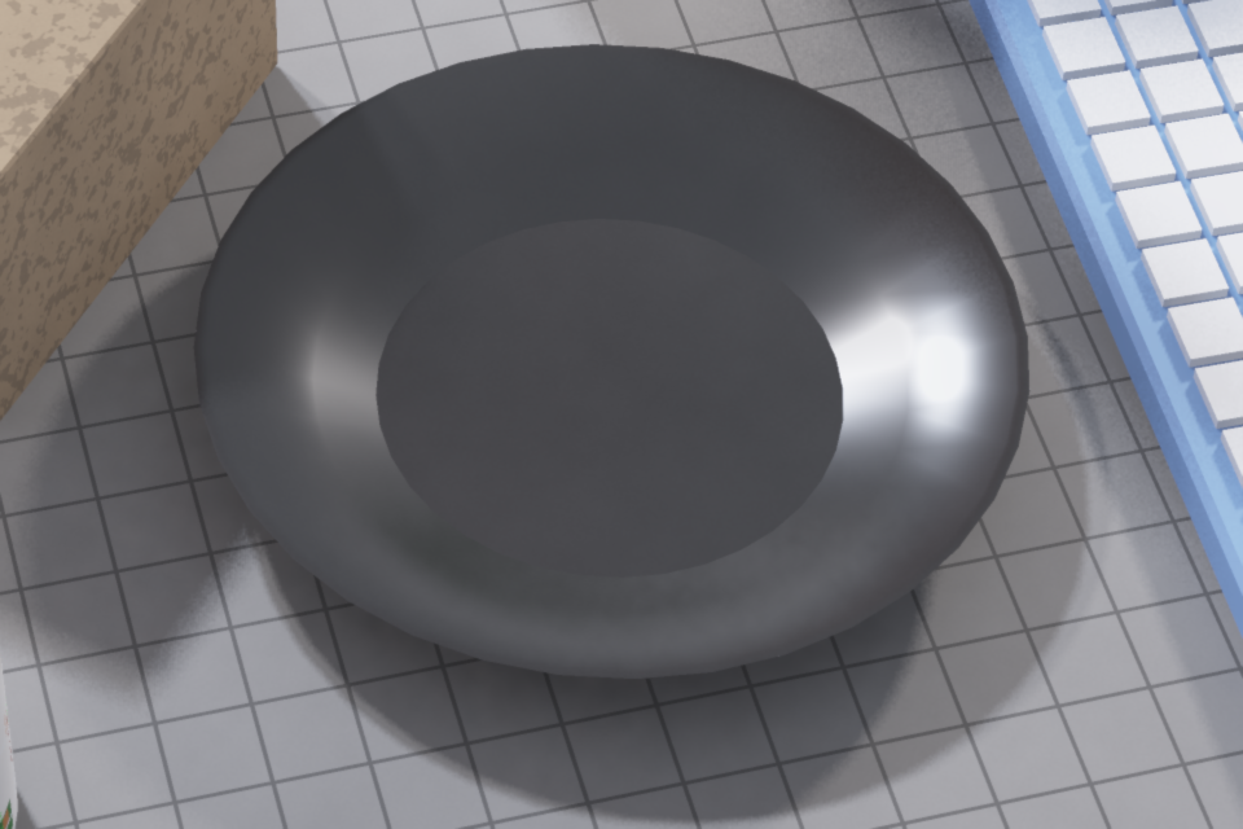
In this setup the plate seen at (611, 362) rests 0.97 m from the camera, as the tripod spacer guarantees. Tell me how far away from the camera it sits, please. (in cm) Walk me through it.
Distance = 97.0 cm (given)
No estimate is needed, so the answer is 97.0 cm.
